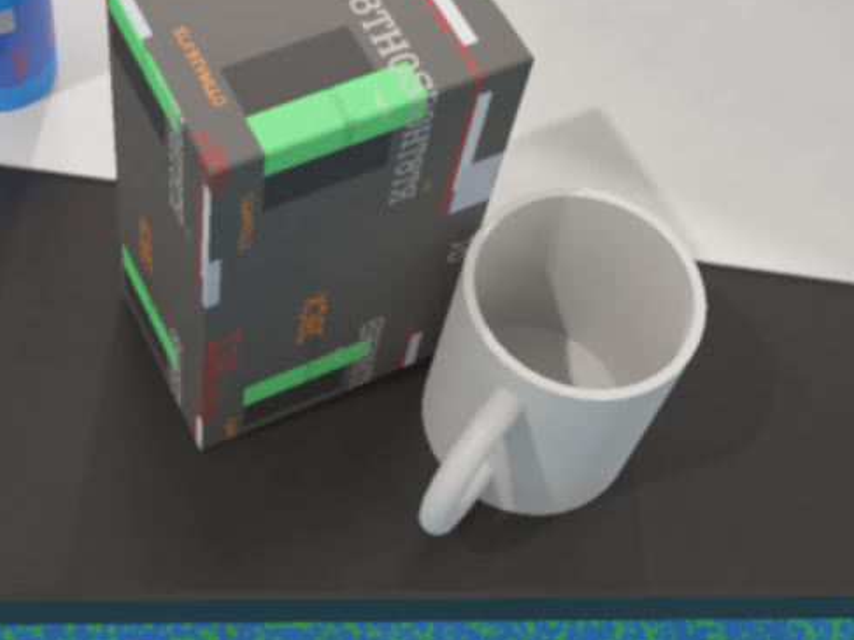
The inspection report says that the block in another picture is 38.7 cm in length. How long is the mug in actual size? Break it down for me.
Depth ≈ 49.2 cm
Opposite edges: (515, 511), (614, 197)
Size in pixels = √((614 − 515)² + (511 − 197)²) = 329 px
Focal length ≈ 1540 px
Real size = depth × size in pixels / focal length = 49.2 × 329 / 1540 = 10.5 cm
